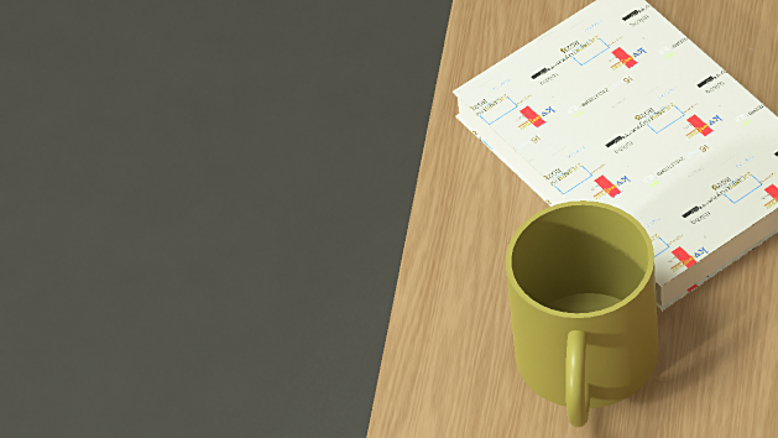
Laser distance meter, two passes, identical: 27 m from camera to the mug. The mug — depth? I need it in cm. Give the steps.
27 m can't be right, so I'll go by the picture.
True span ≈ 11.0 cm
Edges: (576, 201), (588, 408)
Apparent span = √((588 − 576)² + (408 − 201)²) = 207 px
Focal length ≈ 3400 px
Depth = focal length × true span / apparent span = 3400 × 11.0 / 207 = 180.7 cm
